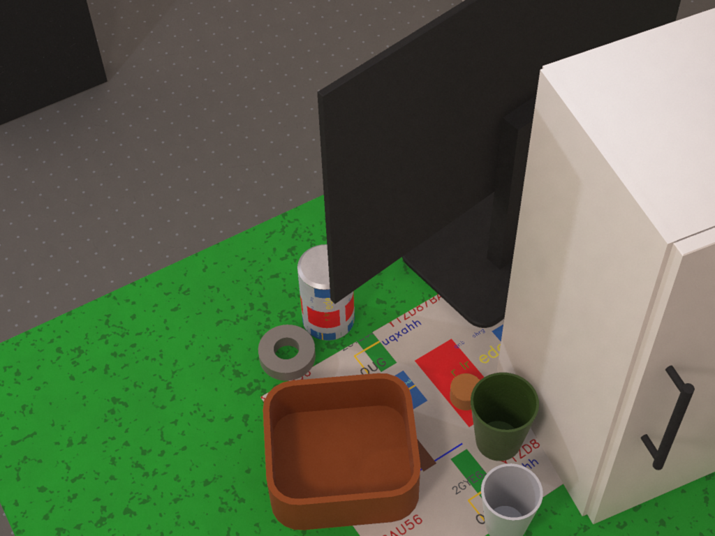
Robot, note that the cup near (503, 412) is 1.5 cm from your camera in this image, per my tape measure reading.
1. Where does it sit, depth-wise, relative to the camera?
That 1.5 cm doesn't fit this picture. I'd estimate 1.464 m.
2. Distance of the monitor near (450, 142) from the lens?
1.351 m
